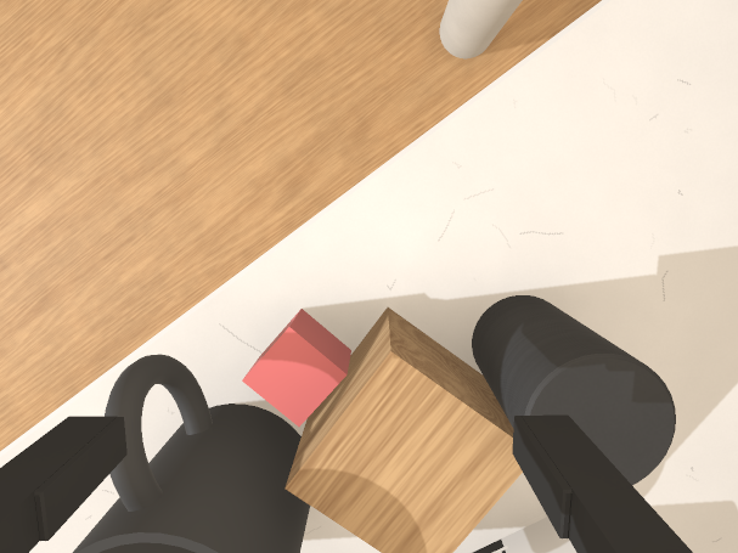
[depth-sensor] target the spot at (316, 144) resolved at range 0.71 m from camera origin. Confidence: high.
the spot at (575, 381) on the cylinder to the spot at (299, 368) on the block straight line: 0.079 m
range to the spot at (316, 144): 0.71 m
